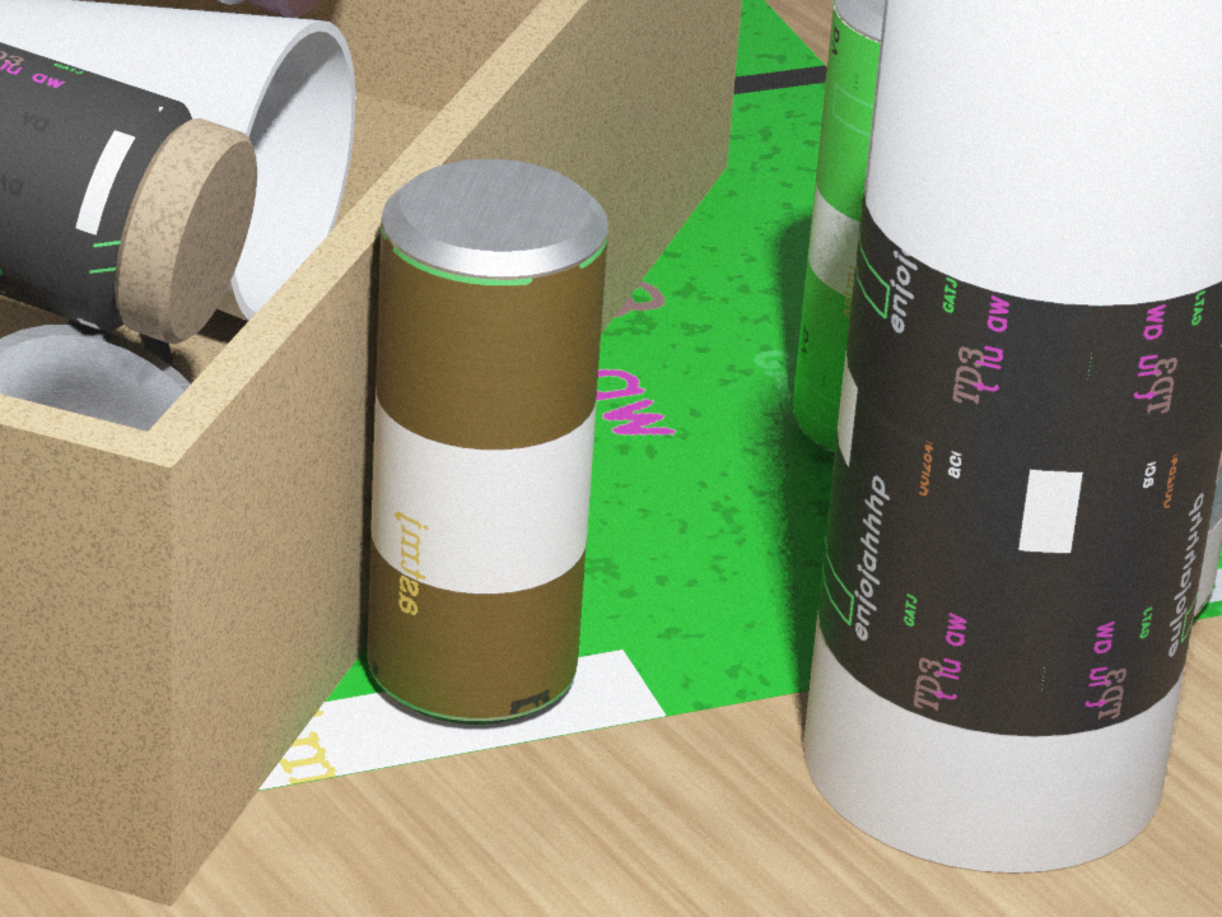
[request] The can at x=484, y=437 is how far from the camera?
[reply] It's 89.8 centimetres away.
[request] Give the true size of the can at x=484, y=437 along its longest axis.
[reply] around 14 centimetres
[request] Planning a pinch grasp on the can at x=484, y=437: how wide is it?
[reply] 5.2 centimetres
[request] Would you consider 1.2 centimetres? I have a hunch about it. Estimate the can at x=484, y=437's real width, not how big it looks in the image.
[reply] Roughly 5.2 centimetres.
